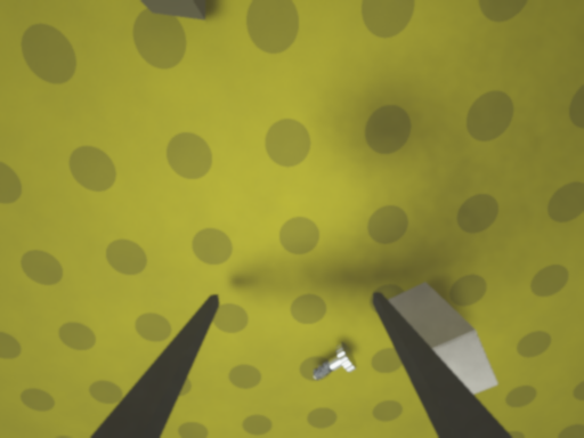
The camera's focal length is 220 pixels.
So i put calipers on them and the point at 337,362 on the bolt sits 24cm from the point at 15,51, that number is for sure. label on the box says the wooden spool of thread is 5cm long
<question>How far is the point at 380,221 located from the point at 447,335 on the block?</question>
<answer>6.5cm</answer>
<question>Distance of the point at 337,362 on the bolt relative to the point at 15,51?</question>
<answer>24cm</answer>
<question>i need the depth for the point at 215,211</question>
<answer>It's 12.8cm away.</answer>
